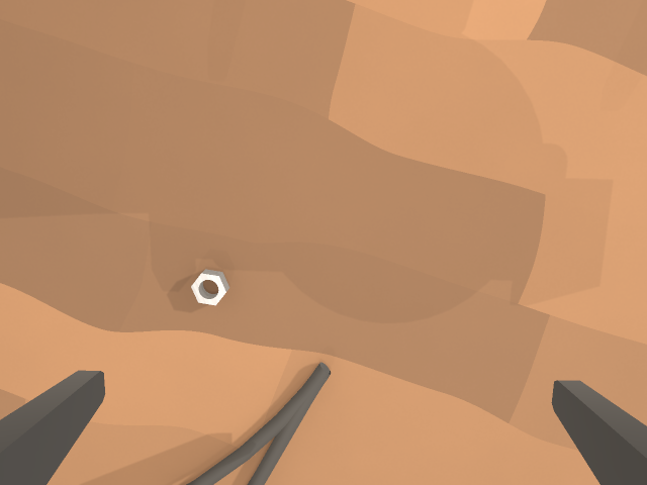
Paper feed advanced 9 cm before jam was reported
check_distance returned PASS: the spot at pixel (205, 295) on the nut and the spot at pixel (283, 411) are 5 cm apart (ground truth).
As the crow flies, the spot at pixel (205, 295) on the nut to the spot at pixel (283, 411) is 5 cm.
